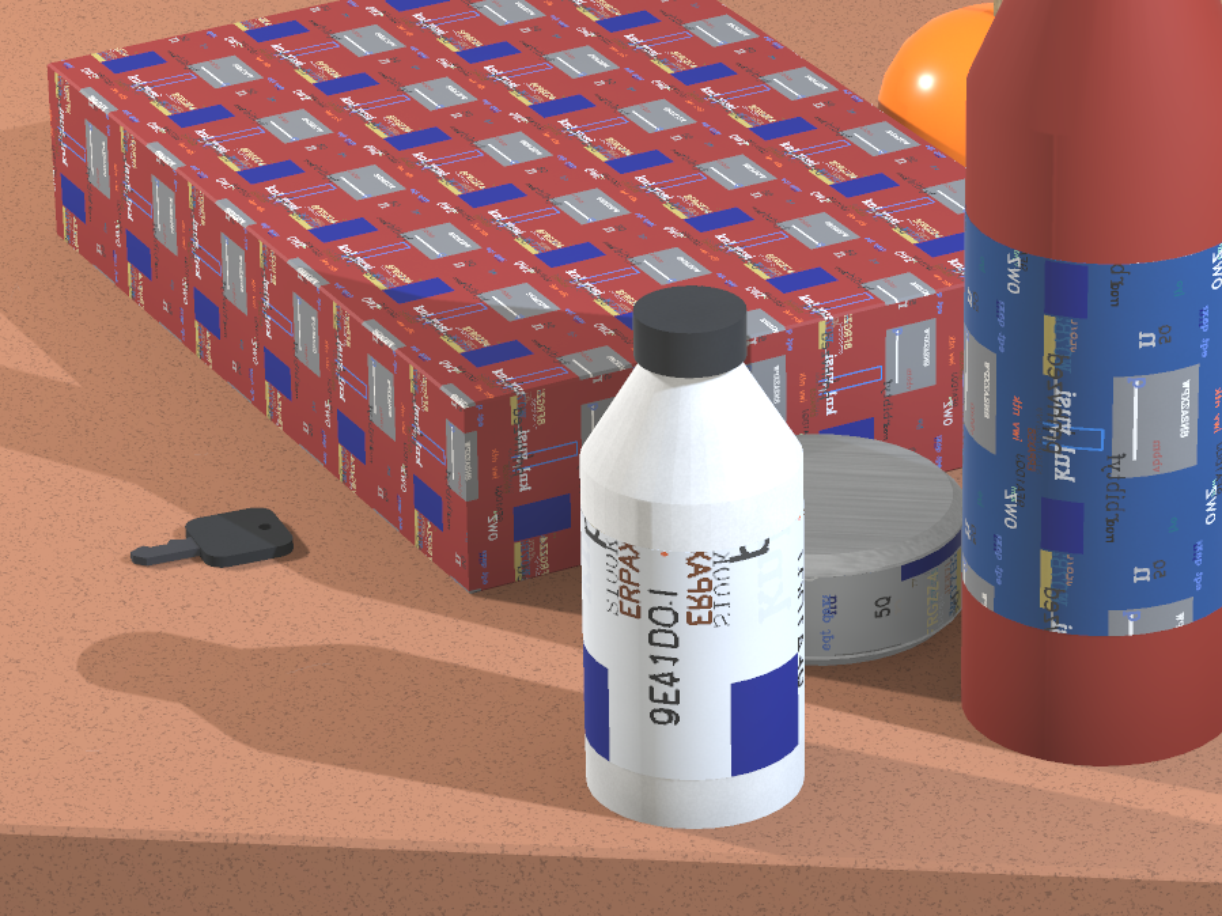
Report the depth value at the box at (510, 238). 2.02 meters
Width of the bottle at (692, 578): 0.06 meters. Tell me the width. 0.06 meters
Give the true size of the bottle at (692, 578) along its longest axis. 0.15 meters
